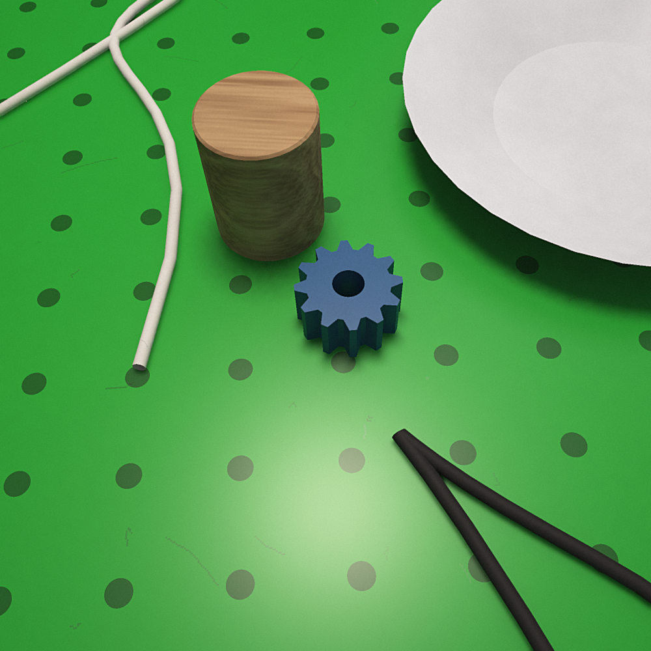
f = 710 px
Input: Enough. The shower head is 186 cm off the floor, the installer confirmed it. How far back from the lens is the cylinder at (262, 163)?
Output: Roughly 20.9 cm from the viewpoint.
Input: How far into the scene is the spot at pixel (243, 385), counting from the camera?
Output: I'd say 22.6 cm.
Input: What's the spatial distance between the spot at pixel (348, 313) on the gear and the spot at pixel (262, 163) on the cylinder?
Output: Roughly 5.2 cm.
